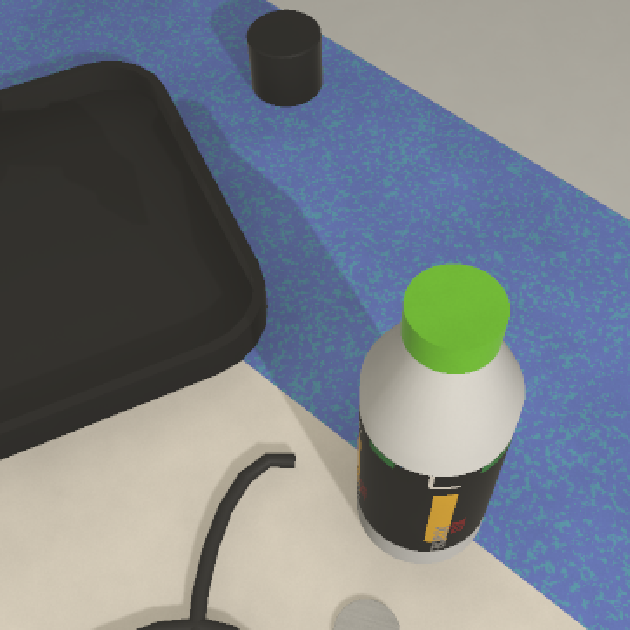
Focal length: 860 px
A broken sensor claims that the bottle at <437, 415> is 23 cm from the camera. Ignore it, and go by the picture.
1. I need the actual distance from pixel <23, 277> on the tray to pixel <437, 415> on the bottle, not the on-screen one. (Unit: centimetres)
approx. 25.7 centimetres
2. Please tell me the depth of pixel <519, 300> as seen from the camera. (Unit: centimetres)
approx. 42 centimetres
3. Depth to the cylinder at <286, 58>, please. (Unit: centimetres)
approx. 47.3 centimetres
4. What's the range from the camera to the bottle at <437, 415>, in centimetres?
approx. 25.7 centimetres
